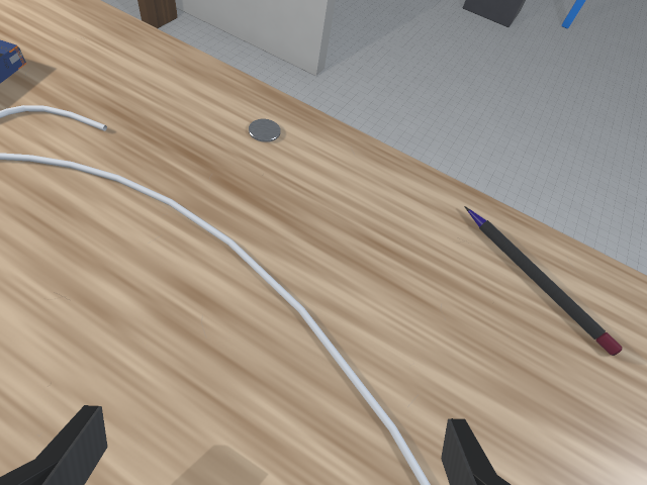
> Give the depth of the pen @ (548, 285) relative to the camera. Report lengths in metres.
The camera is 0.236 metres from the pen @ (548, 285).
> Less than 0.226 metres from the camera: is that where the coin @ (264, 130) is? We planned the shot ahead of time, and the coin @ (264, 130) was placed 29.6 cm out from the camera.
No.
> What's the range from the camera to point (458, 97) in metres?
Depth: 1.621 metres.
